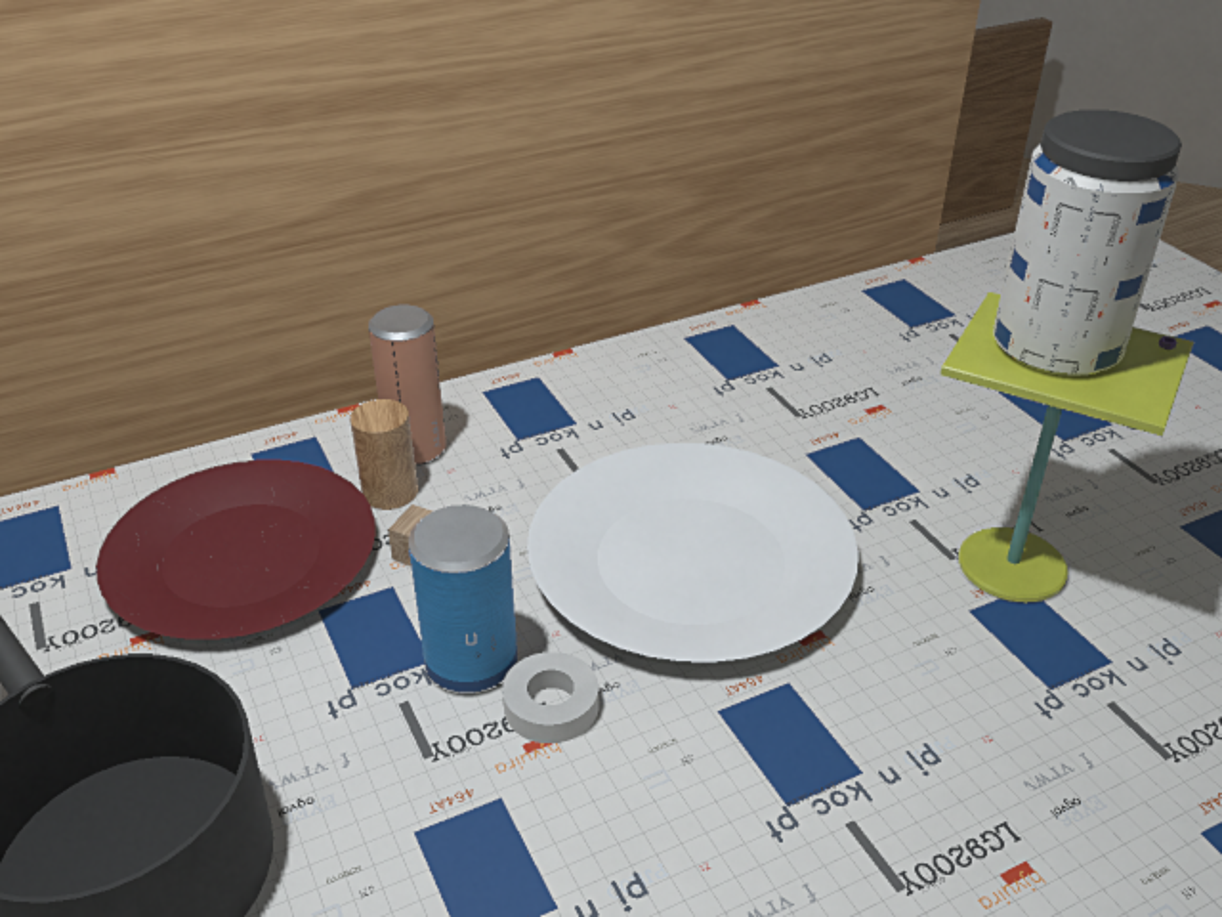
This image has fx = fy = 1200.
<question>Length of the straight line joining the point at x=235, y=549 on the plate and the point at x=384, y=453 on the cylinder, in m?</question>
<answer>0.139</answer>
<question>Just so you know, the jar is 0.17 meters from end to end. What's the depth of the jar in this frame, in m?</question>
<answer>0.747</answer>
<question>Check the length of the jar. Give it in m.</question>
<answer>0.17</answer>
